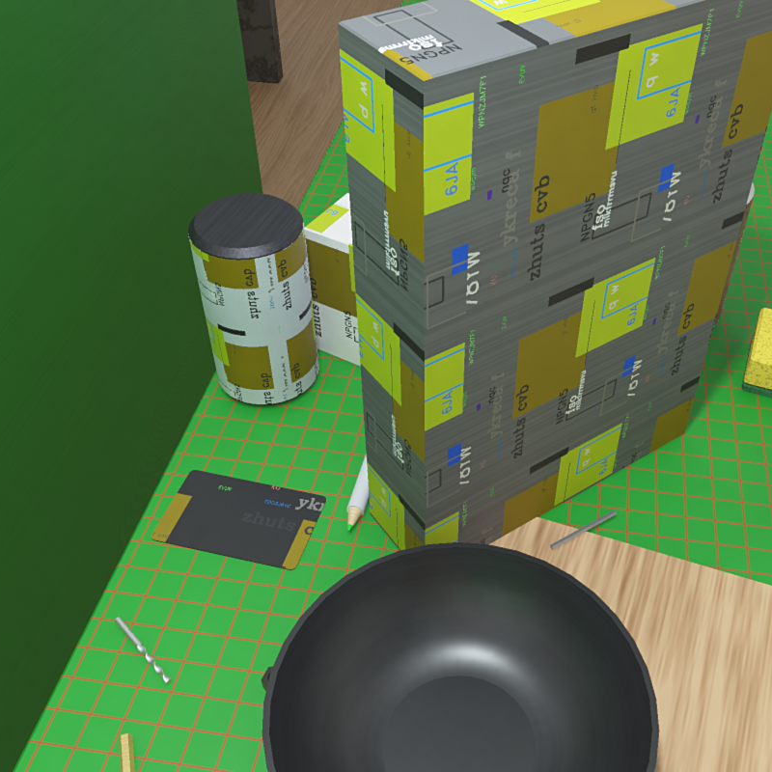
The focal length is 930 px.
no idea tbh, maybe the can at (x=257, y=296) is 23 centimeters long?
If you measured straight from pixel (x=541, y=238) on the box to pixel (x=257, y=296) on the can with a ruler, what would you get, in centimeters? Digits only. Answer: 21
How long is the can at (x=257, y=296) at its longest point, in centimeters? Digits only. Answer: 13
